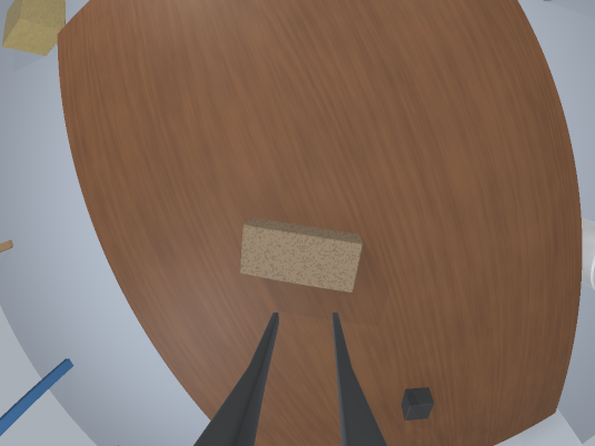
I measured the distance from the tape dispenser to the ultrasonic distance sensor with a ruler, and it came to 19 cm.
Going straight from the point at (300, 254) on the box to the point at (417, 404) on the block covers 23.5 cm.
